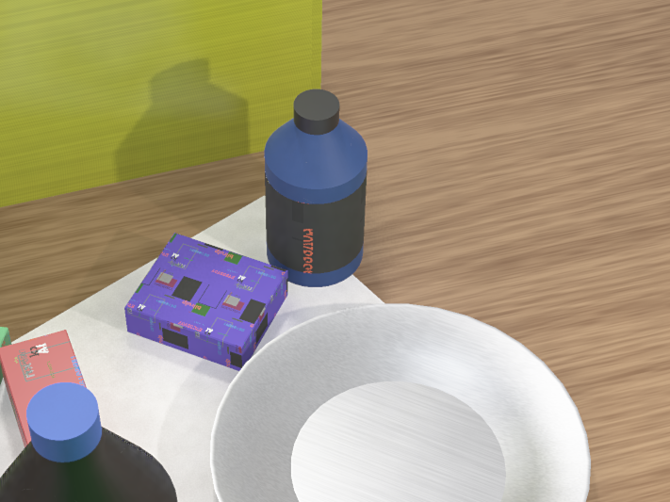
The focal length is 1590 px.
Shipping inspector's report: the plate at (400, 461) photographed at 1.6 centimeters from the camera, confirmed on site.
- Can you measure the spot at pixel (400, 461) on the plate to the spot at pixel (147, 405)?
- roughly 17.1 centimeters
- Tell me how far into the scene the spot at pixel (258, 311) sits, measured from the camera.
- roughly 106.9 centimeters
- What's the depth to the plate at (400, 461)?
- It looks closer to 101.8 centimeters, so I'd double-check that 1.6 centimeters.
